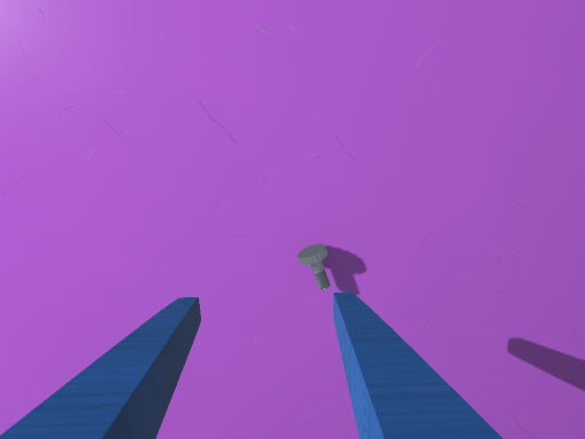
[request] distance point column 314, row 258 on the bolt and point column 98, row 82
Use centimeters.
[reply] 16.9 centimeters
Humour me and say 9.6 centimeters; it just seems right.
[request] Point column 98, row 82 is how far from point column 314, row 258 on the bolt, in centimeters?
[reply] 16.9 centimeters
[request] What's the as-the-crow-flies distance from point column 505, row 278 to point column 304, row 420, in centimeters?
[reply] 18.6 centimeters
